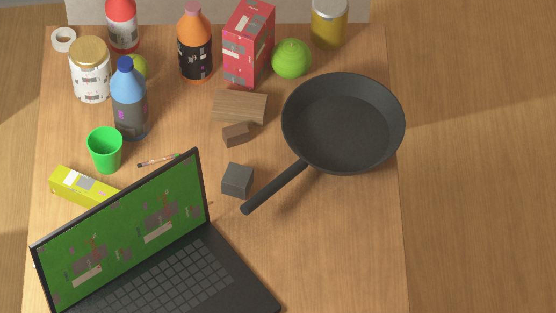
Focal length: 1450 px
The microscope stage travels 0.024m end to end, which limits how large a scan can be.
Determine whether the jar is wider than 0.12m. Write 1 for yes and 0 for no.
0

